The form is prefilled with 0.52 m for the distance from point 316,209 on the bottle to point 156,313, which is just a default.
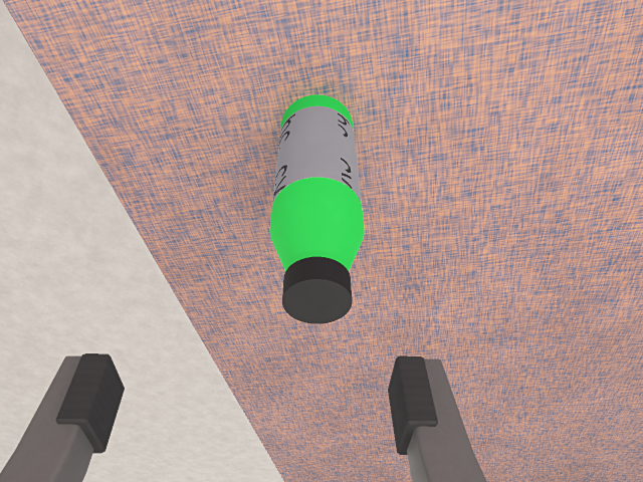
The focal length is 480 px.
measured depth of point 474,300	0.431 m
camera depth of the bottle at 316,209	0.217 m
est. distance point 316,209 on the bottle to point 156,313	1.806 m
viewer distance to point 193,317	0.446 m
